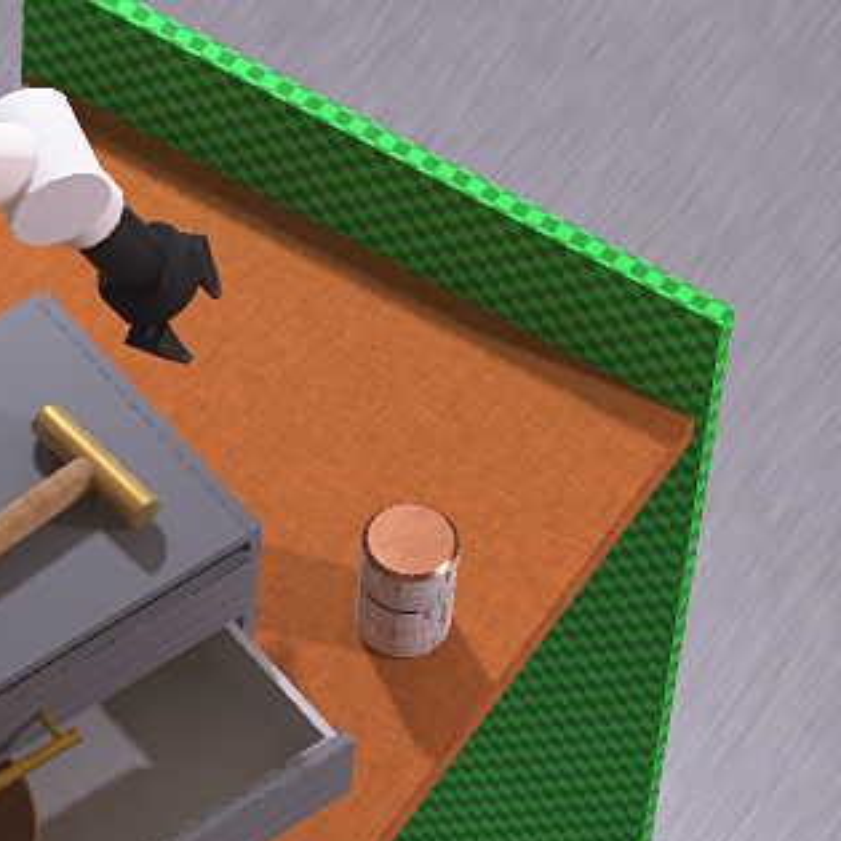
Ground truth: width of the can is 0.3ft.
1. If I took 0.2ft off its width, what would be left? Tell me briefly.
Going by the figure you gave, it's 0.1ft.
